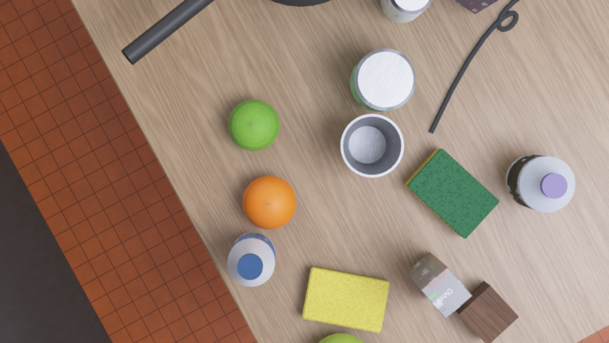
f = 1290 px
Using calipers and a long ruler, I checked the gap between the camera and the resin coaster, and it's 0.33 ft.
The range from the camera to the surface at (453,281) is 5 ft.
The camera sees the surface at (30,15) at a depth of 8 ft.
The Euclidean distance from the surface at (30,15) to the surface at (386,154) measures 3 ft.
